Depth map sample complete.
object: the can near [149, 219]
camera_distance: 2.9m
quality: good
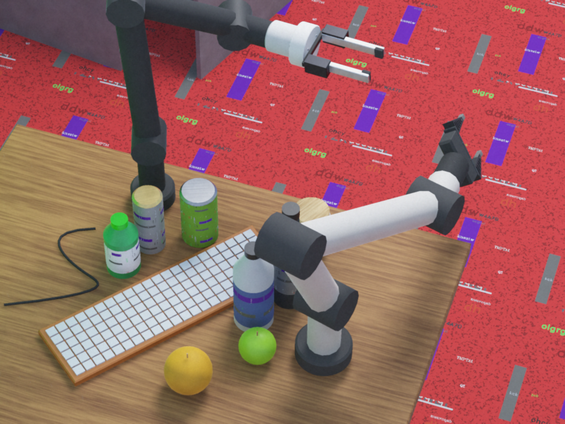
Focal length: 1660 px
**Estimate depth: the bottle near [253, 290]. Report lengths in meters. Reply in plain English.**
The depth of the bottle near [253, 290] is 2.77m.

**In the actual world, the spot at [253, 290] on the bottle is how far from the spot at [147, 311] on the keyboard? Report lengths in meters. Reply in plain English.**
The distance from the spot at [253, 290] on the bottle to the spot at [147, 311] on the keyboard is 0.21m.

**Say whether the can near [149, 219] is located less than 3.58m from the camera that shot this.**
yes

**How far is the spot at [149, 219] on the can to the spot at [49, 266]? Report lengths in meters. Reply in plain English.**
The direct distance between the spot at [149, 219] on the can and the spot at [49, 266] works out to 0.21m.

